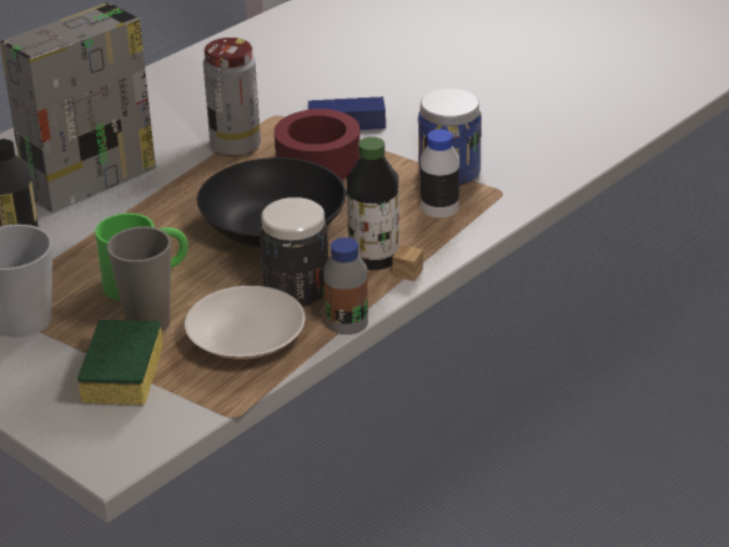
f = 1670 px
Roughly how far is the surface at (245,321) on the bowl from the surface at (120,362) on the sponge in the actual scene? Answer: 17 centimeters
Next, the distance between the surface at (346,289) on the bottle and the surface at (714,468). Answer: 109 centimeters
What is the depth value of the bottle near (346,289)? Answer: 182 centimeters
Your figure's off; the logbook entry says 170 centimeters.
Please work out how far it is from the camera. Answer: 170 centimeters
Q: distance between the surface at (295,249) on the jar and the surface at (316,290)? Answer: 6 centimeters
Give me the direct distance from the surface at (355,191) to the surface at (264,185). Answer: 20 centimeters
